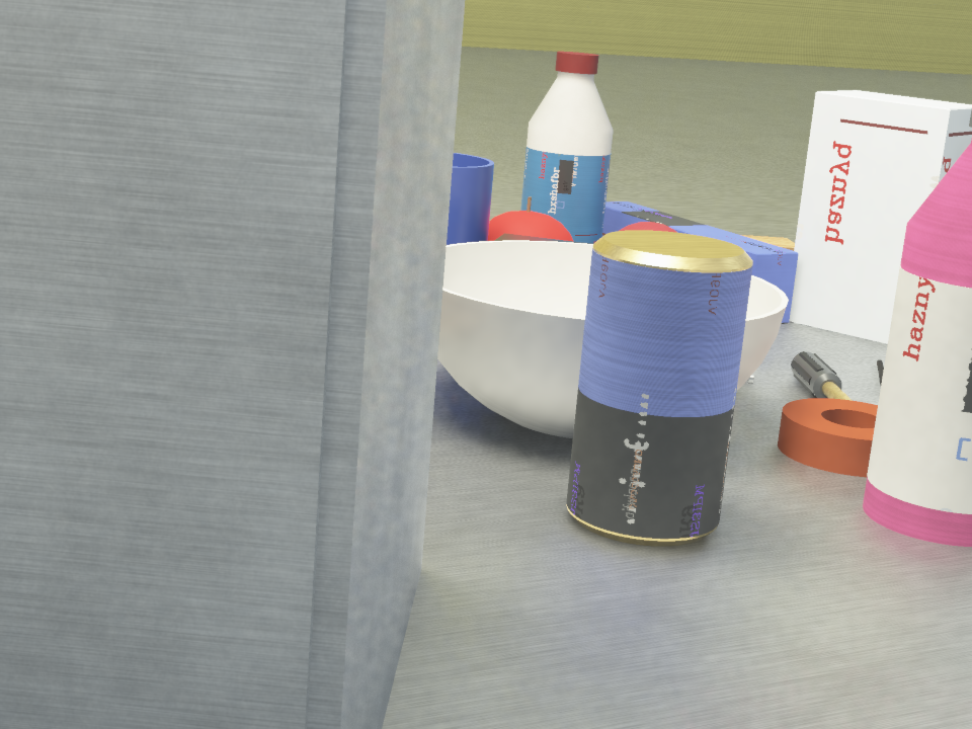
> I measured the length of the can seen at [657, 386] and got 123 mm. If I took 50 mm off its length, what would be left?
73 mm.
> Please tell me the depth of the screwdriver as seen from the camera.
Approximately 807 mm.
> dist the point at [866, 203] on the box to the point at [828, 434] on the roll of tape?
Approximately 302 mm.
